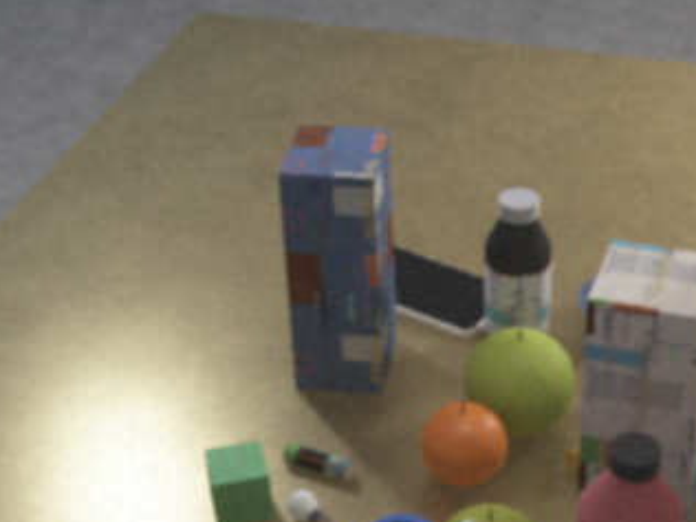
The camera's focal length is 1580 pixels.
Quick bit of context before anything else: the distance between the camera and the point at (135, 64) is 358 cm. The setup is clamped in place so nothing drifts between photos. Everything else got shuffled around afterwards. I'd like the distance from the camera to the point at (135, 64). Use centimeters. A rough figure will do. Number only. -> 358
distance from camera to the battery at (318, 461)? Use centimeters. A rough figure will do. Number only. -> 127
